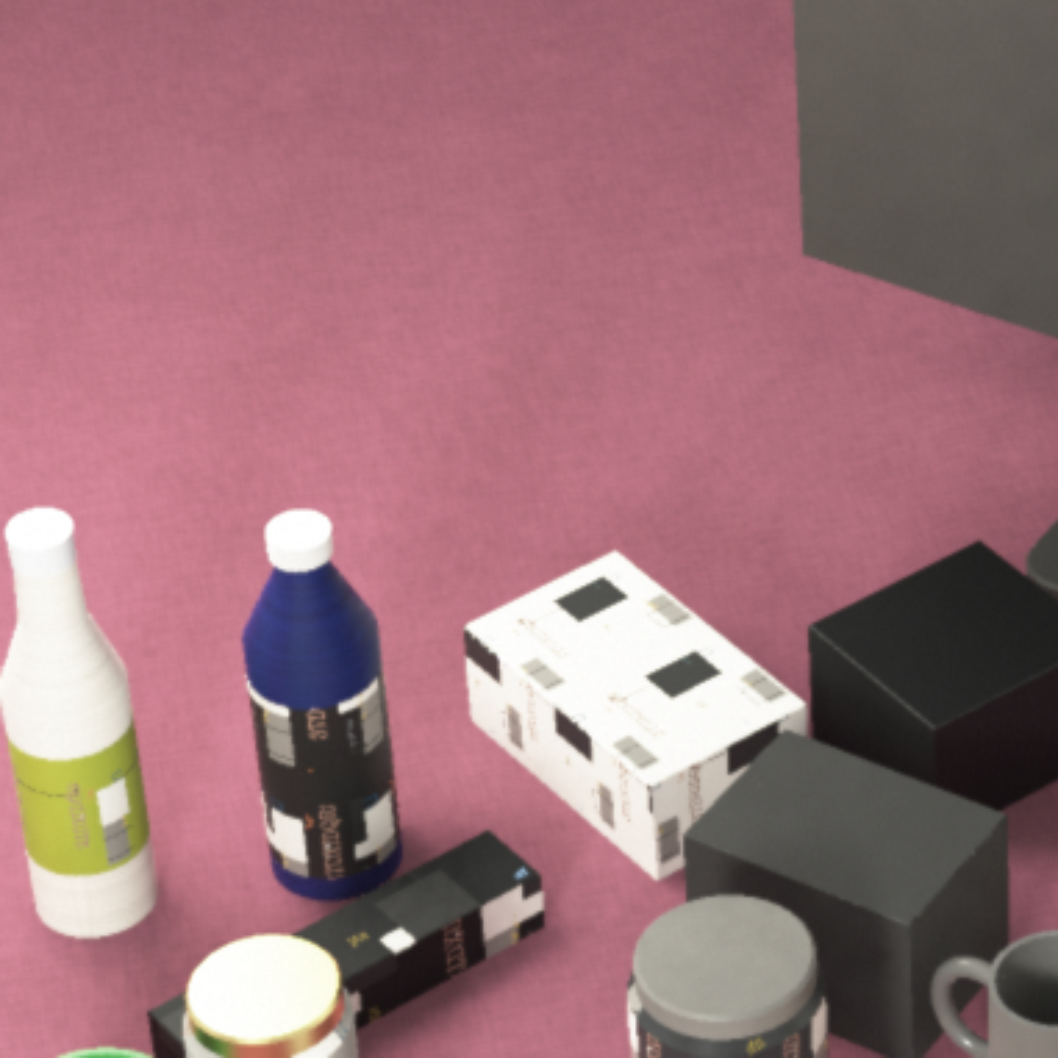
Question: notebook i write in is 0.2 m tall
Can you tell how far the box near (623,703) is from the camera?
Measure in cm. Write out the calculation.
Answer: Real size ≈ 11.2 cm
Edges: (547, 782), (693, 614)
Size in pixels = √((693 − 547)² + (782 − 614)²) = 223 px
Focal length ≈ 4890 px
Depth = focal length × real size ÷ size in pixels = 4890 × 11.2 ÷ 223 = 245.6 cm
